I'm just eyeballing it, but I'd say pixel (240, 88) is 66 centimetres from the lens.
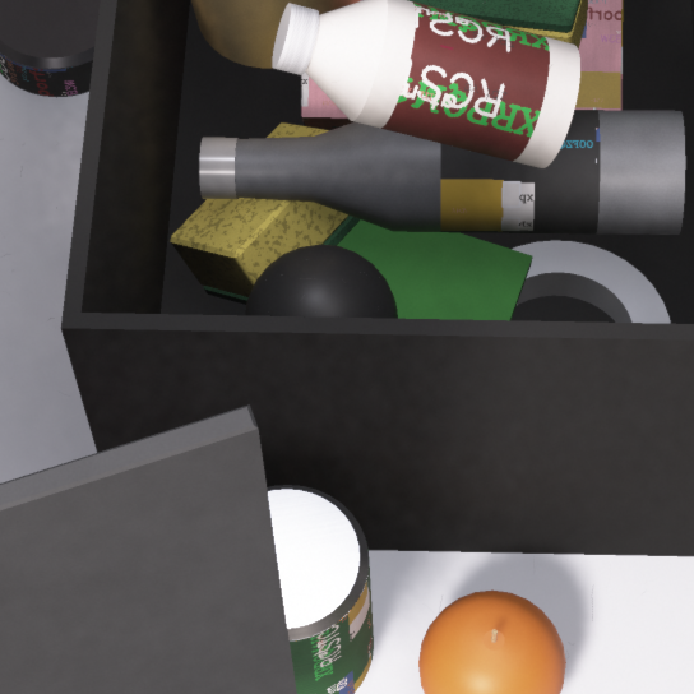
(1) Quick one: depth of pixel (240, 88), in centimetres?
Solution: about 122.4 cm
